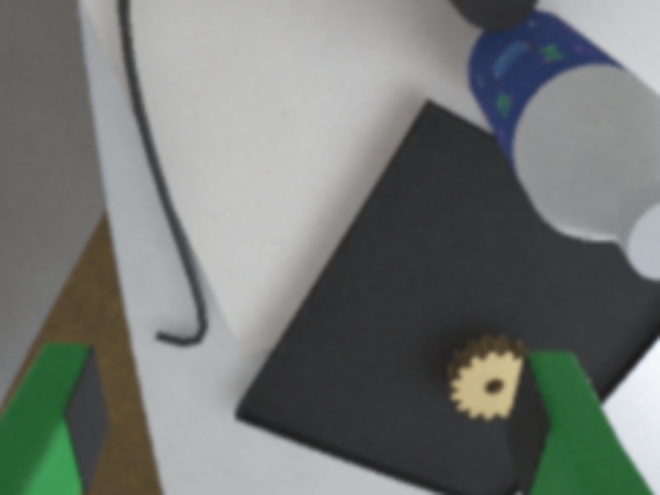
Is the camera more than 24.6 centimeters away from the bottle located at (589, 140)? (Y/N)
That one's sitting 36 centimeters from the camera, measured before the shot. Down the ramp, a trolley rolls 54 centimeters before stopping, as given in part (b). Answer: Y
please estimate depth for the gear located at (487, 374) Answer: 68.3 centimeters
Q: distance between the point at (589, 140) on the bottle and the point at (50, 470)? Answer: 30.9 centimeters
